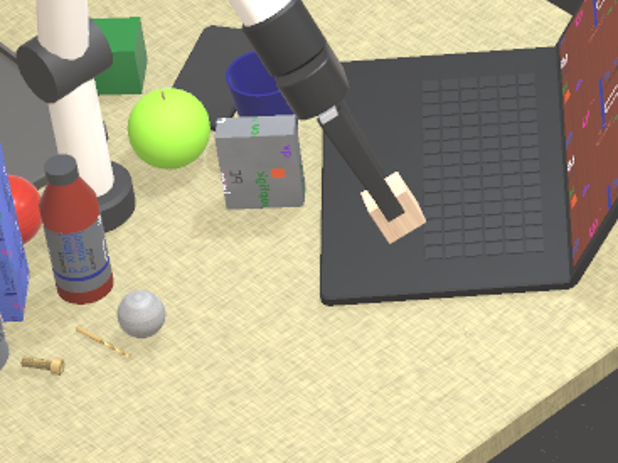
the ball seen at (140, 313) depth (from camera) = 3.1 meters
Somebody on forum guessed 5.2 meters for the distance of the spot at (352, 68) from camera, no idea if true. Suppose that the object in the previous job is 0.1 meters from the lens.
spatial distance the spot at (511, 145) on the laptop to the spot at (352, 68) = 0.2 meters
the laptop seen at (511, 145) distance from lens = 3.3 meters
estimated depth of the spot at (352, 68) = 3.4 meters
